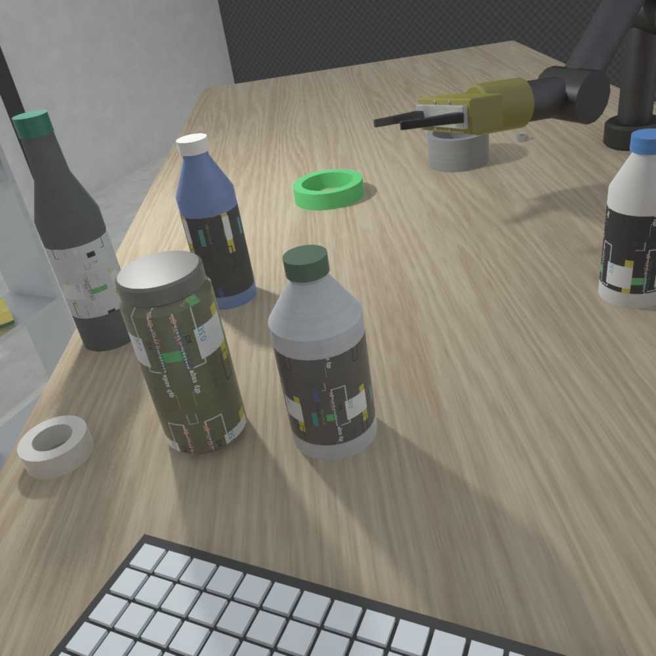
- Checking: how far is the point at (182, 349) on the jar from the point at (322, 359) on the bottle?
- 9.9 cm
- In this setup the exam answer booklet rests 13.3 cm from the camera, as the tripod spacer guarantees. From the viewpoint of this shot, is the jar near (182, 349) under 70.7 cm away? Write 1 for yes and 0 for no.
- 1
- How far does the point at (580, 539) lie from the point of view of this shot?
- 38.7 cm
